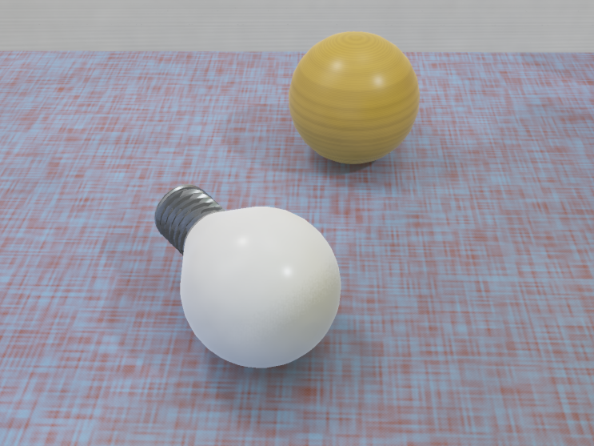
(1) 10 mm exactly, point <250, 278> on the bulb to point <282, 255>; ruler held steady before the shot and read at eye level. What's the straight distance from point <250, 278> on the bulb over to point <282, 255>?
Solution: 10 mm
